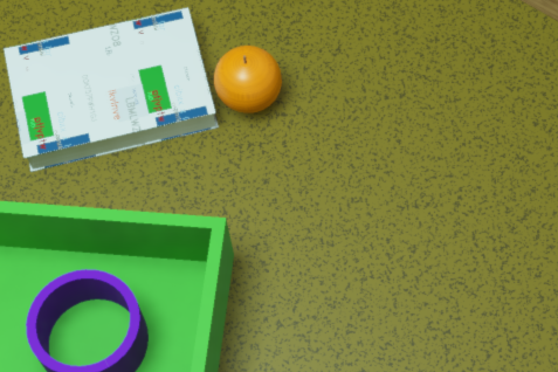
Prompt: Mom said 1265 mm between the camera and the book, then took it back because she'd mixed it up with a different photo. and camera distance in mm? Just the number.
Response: 1155

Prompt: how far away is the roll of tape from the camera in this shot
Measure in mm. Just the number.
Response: 1073

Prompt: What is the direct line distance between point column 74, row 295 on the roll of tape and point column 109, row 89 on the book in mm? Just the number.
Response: 200

